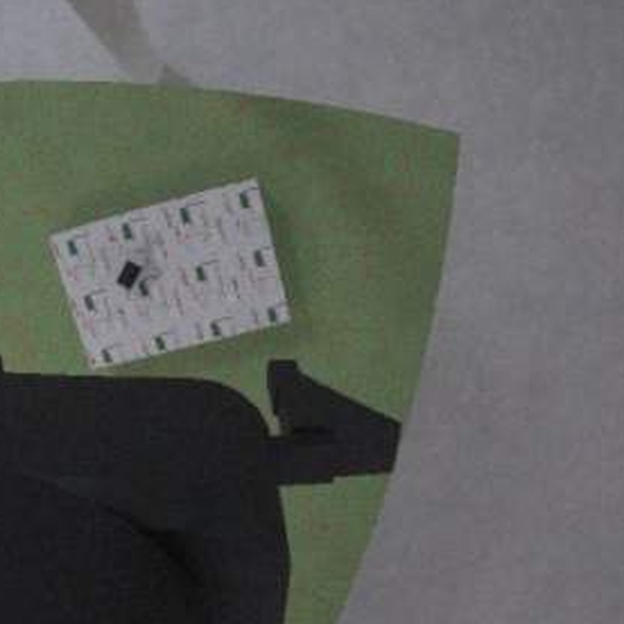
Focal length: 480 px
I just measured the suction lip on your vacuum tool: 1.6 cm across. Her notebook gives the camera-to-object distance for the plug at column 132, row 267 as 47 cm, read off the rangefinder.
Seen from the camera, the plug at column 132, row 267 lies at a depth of 47 cm.
